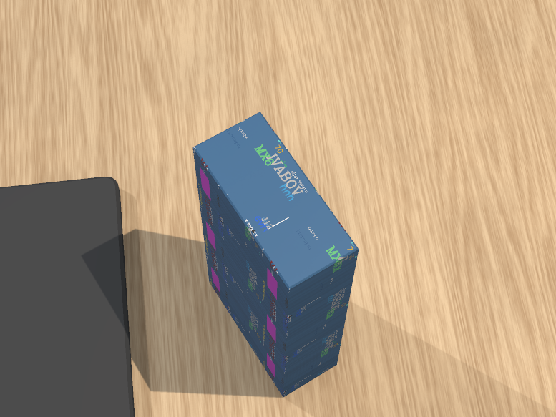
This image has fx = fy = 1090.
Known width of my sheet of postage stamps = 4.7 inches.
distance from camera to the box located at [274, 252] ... 19.4 inches.
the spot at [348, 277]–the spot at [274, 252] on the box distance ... 1.9 inches.
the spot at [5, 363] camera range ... 25 inches.
